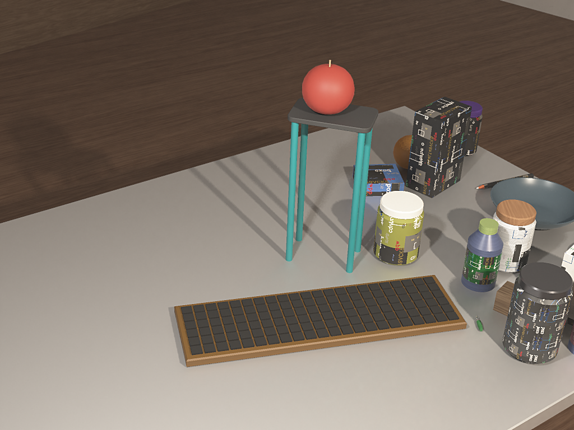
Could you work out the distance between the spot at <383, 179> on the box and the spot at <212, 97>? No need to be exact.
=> 2 m
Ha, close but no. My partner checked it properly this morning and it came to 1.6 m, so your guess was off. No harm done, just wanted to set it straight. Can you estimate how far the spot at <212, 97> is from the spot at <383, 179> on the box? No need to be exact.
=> 1.6 m
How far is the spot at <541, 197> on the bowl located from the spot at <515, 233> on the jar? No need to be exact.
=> 0.2 m
